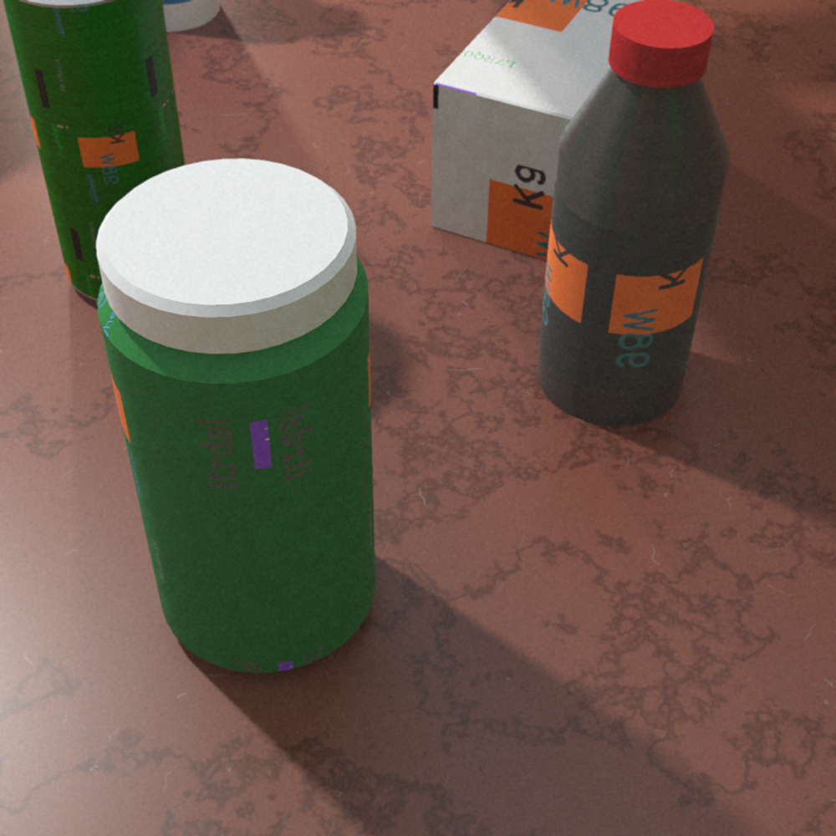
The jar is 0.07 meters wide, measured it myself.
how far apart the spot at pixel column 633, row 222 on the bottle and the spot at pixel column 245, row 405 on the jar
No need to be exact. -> About 0.17 meters.
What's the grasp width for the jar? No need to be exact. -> 0.07 meters.
